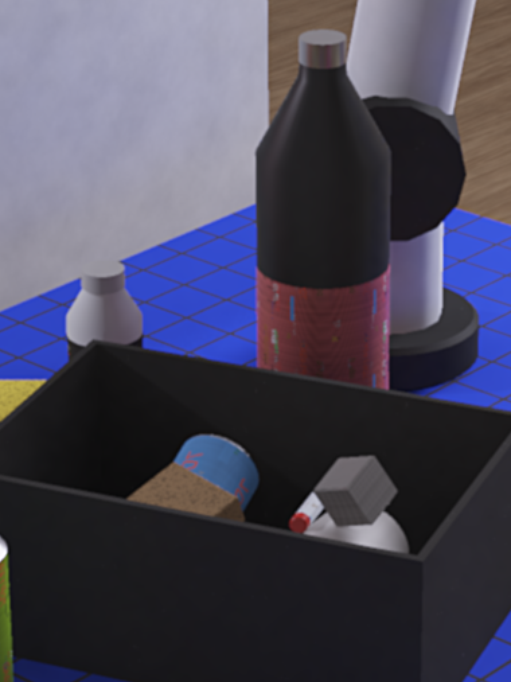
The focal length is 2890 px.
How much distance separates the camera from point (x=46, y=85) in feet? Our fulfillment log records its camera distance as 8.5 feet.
8.5
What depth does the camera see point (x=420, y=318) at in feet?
7.7
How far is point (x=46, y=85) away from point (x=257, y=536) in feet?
2.8
